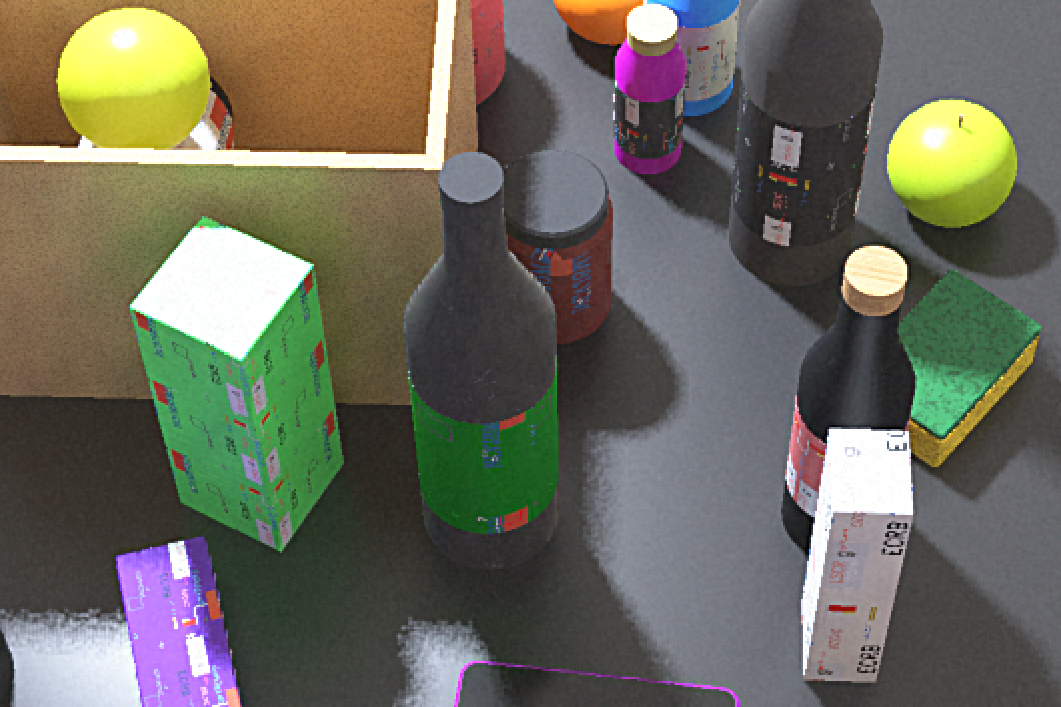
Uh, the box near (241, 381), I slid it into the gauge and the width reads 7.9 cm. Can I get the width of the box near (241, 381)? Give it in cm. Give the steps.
Real size ≈ 7.9 cm (from the question)
So the width is 7.9 cm.
